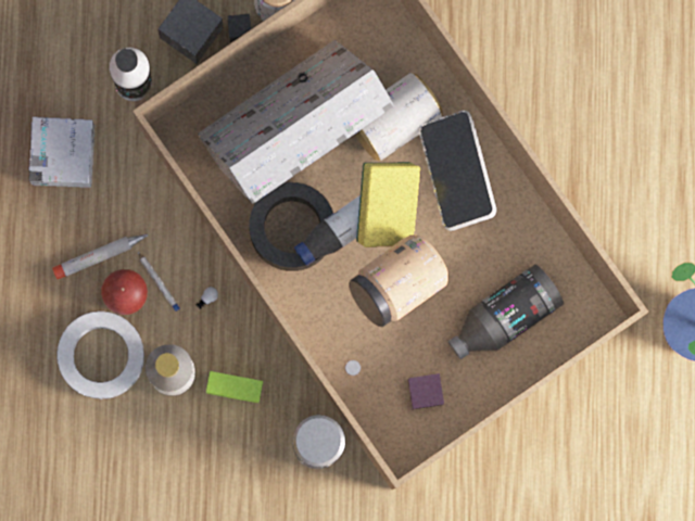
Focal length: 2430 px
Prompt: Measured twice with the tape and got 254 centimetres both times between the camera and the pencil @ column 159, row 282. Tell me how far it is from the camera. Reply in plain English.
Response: You said it's 254 centimetres.

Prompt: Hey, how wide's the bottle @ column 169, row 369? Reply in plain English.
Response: 5 centimetres

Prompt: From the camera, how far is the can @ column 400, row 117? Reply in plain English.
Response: The depth is 251 centimetres.

